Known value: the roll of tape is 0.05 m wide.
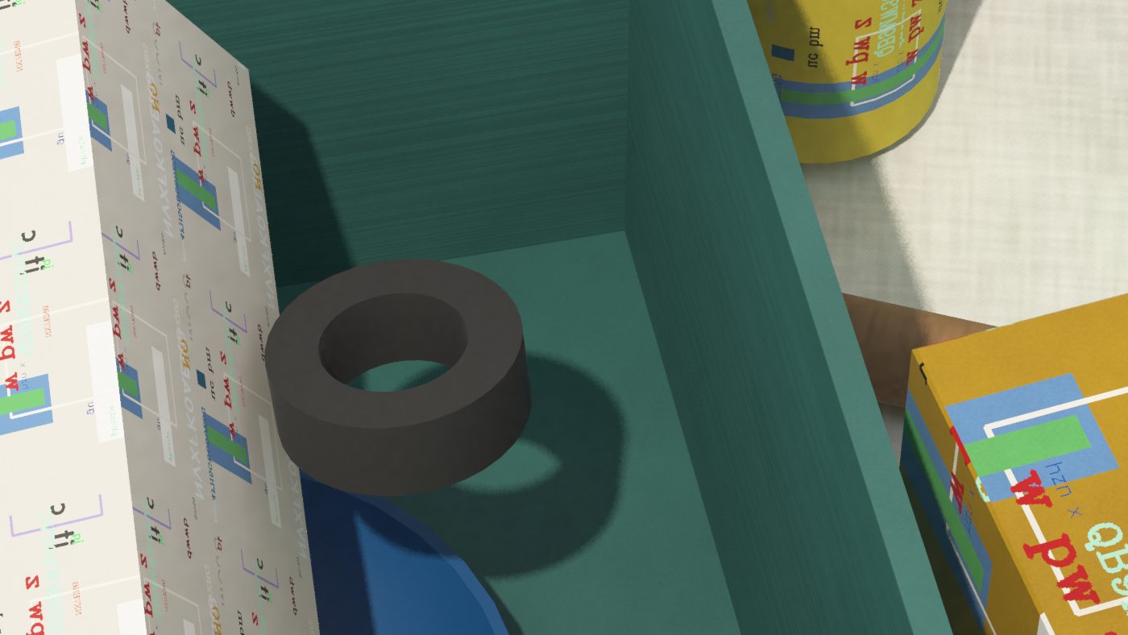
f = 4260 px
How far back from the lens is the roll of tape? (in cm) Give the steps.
Real size = 5.0 cm (given)
Endpoints: (271, 395), (526, 359)
Size in pixels = sqrt((526 - 271)^2 + (395 - 359)^2) = 258 px
Distance from the camera = focal length * real size / size in pixels = 4260 * 5.0 / 258 = 82.6 cm
